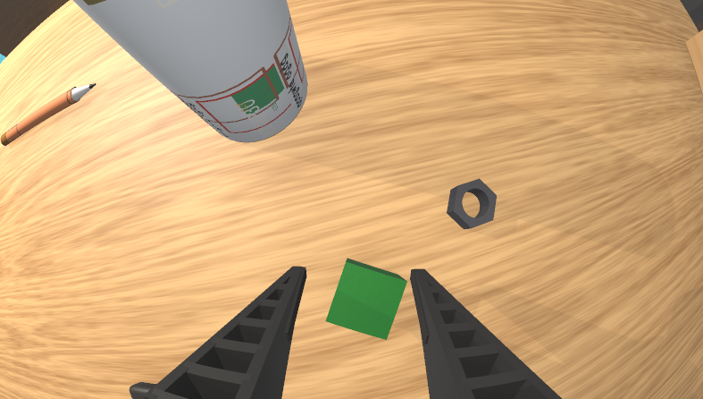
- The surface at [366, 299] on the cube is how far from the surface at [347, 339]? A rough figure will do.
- I'd say 3 centimeters.
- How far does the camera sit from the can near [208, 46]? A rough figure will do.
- The depth is 6 centimeters.
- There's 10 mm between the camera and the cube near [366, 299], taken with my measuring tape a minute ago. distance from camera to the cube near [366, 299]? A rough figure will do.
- Roughly 10 centimeters. The 10 mm figure must have the wrong number or unit.
